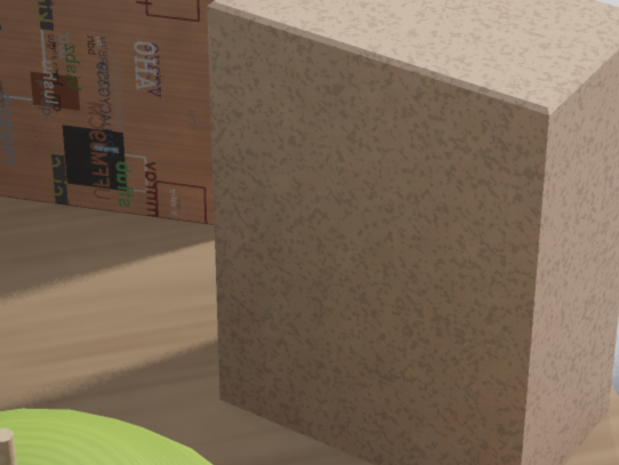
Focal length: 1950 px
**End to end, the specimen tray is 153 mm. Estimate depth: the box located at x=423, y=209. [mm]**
325 mm

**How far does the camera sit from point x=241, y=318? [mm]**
363 mm

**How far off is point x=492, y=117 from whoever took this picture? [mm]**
307 mm

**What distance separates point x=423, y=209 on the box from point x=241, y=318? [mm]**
54 mm

